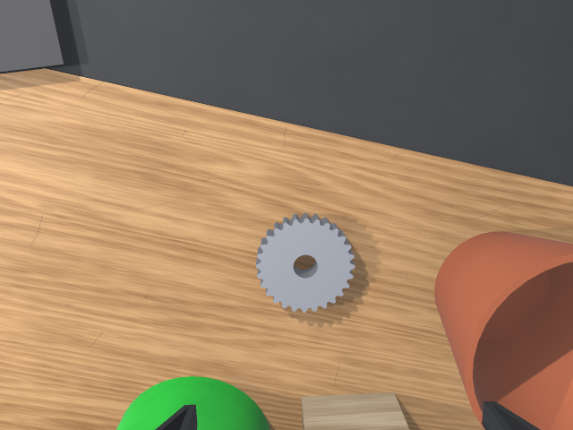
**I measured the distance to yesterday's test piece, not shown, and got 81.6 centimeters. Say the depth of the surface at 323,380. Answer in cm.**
26.5 centimeters

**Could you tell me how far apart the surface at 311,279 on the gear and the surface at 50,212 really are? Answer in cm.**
13.7 centimeters

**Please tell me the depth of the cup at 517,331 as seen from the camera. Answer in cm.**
25.6 centimeters

